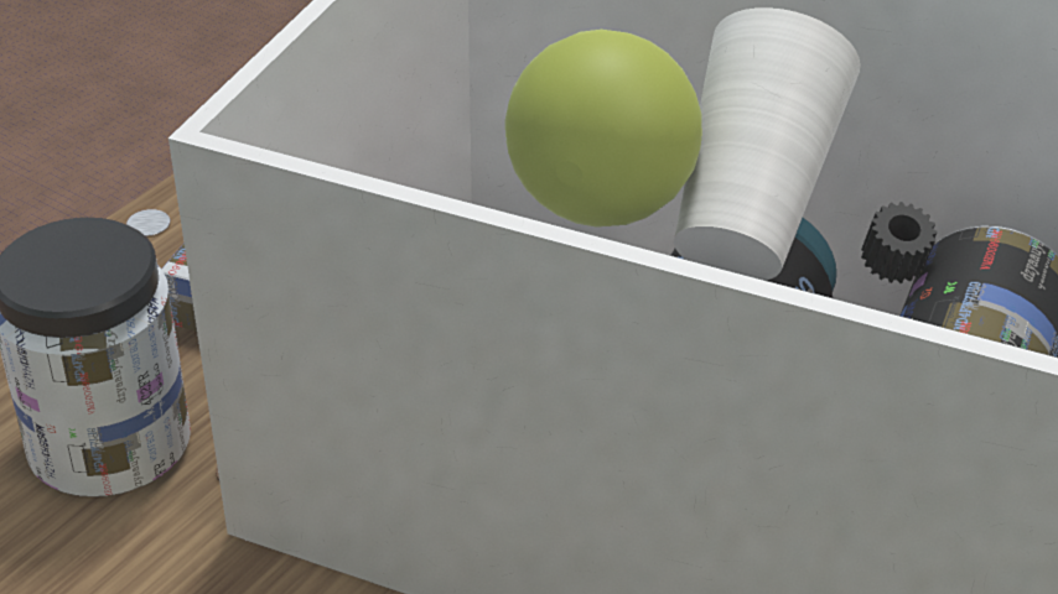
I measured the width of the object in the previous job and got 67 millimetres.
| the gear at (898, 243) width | 28 millimetres |
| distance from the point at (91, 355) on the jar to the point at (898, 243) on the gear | 357 millimetres |
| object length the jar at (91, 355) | 129 millimetres |
